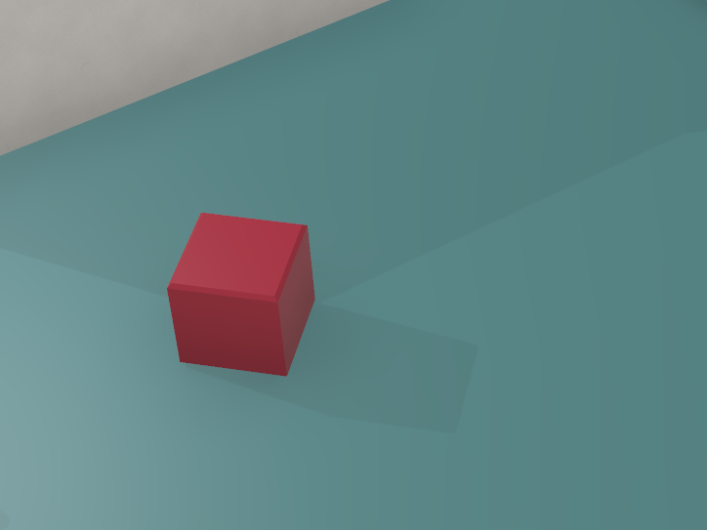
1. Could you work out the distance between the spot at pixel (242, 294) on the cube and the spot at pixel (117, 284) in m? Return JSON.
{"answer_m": 0.084}
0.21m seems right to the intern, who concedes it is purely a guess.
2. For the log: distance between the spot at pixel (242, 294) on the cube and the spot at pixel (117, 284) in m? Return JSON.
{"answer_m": 0.084}
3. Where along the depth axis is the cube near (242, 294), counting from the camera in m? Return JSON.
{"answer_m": 0.665}
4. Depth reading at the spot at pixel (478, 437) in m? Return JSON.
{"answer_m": 0.663}
